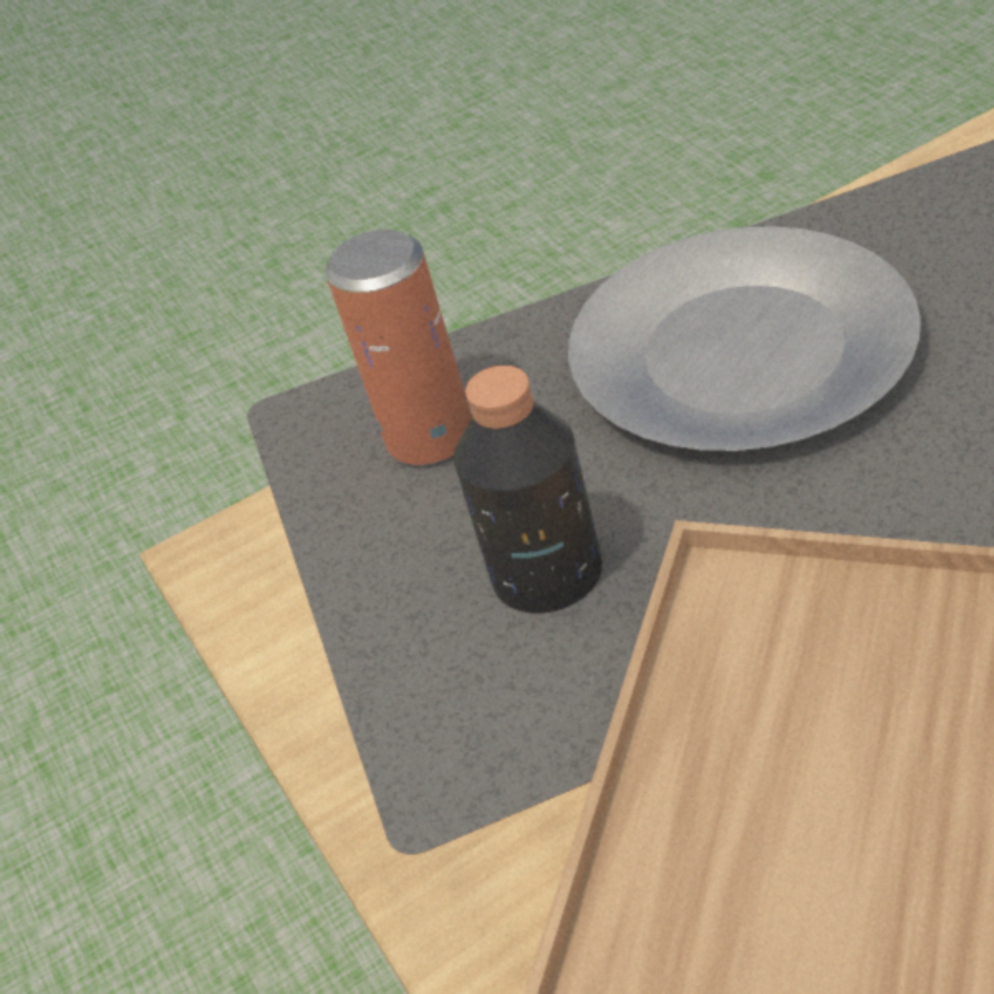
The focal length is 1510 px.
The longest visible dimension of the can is 14cm.
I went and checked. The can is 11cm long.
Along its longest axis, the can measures 11cm.
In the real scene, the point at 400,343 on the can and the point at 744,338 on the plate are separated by 17cm, point to point.
